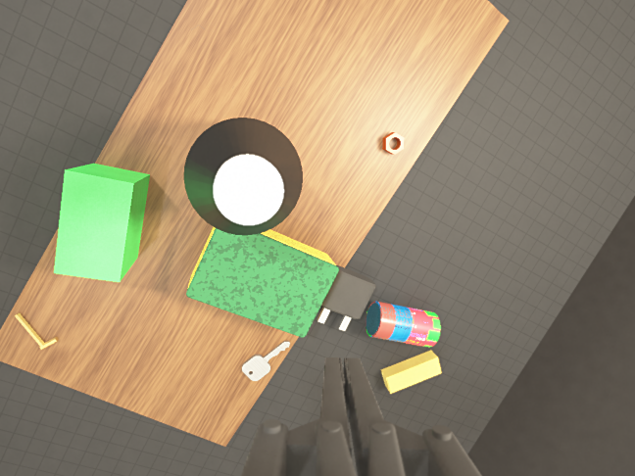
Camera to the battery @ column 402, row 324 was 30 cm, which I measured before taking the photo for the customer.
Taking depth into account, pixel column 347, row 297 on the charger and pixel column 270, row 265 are 7 cm apart.
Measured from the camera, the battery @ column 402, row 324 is 30 cm away.
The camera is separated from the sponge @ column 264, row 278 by 26 cm.
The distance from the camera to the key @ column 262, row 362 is 31 cm.
